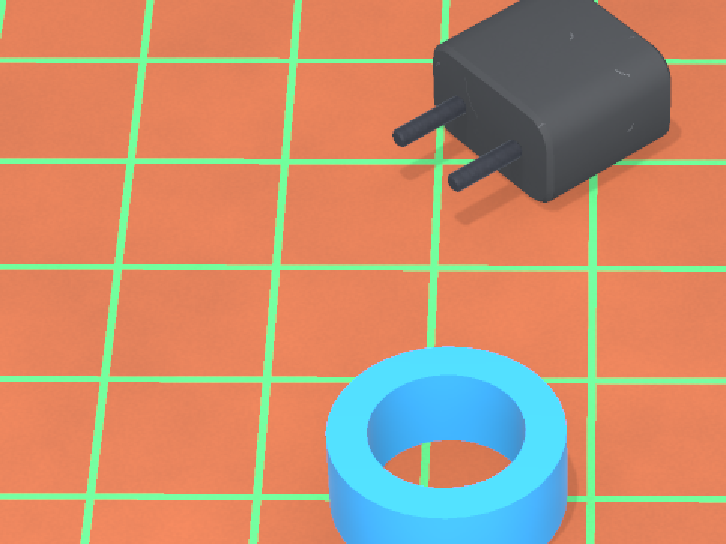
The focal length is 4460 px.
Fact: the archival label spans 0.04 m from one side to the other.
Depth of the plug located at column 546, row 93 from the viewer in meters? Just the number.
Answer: 0.961
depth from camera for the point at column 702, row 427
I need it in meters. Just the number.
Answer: 0.922
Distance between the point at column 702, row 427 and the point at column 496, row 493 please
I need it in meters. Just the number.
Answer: 0.059
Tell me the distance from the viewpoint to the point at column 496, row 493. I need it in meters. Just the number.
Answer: 0.885
